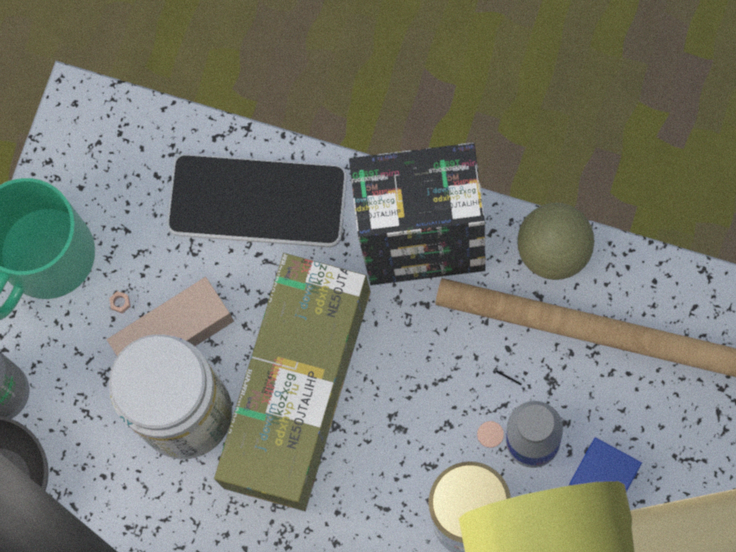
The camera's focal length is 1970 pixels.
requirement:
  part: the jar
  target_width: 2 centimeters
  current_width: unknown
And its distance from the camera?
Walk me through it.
Real span ≈ 8.0 cm
Opposite edges: (135, 432), (206, 361)
Apparent span = sqrt((206 - 135)^2 + (432 - 361)^2) = 100 px
Depth = focal length * real span / apparent span = 1970 * 8.0 / 100 = 157.6 cm
